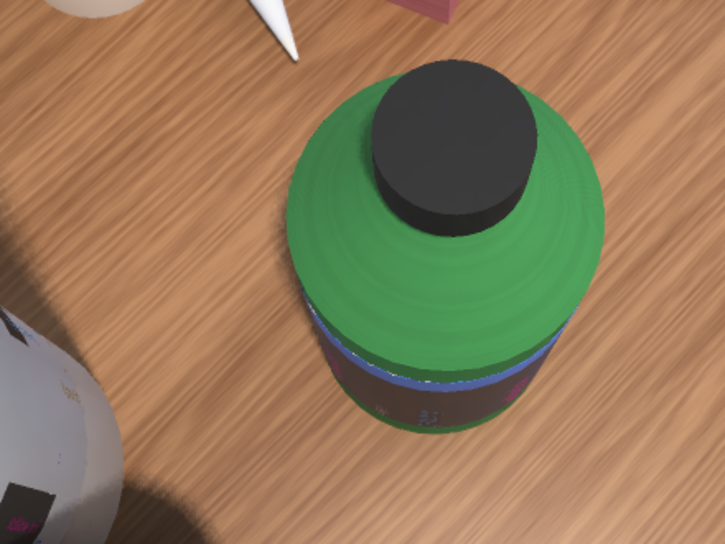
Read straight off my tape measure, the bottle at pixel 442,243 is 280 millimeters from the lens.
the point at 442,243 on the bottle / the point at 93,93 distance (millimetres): 243
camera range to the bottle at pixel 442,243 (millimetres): 280
